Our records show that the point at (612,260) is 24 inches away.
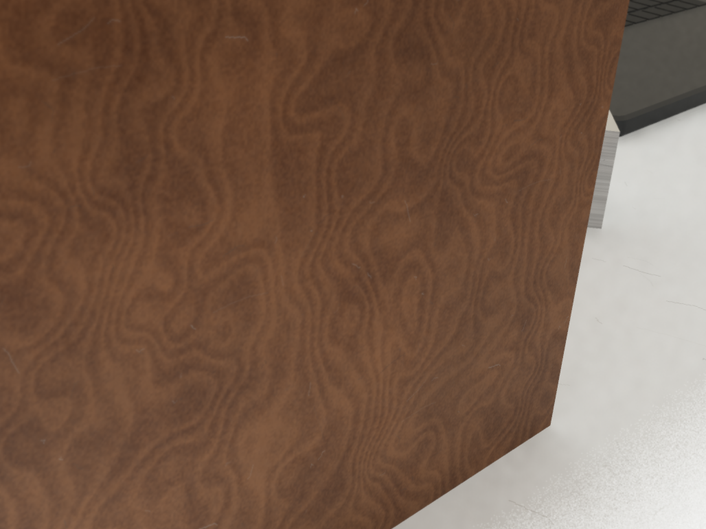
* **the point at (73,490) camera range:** 11.3 inches
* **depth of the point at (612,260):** 24 inches
